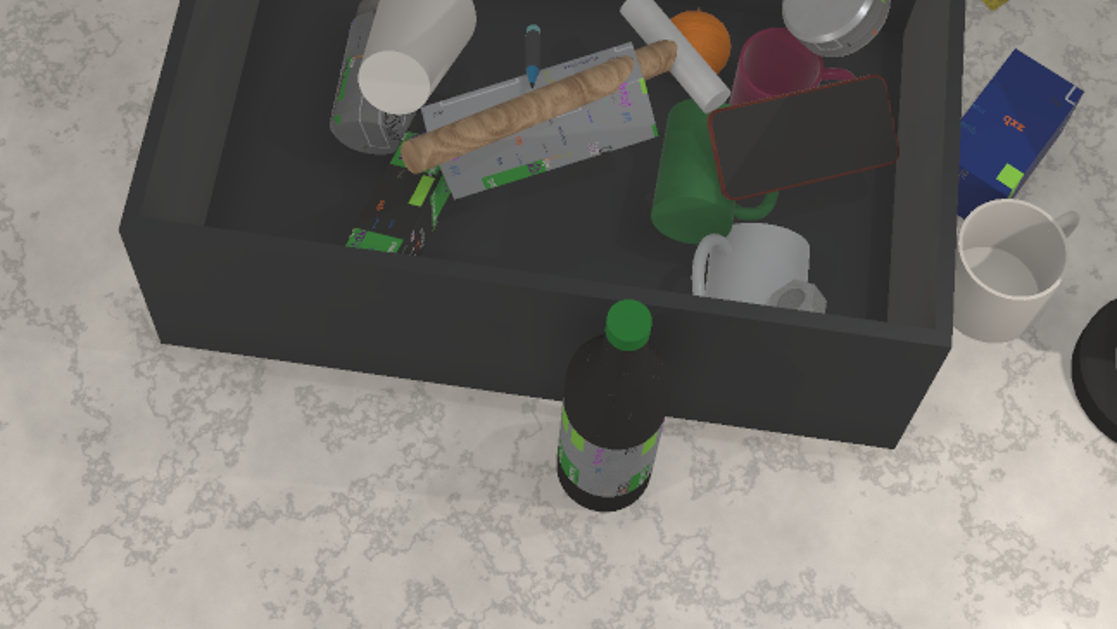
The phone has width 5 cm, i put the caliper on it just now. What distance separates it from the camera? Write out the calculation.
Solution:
True size = 5.0 cm (as stated)
Edge pixels: (793, 92), (813, 183)
Size in the image = sqrt((813 - 793)**2 + (183 - 92)**2) = 93 px
Focal length ~ 1980 px
Depth = focal length * true size / size in the image = 1980 * 5.0 / 93 = 106.5 cm
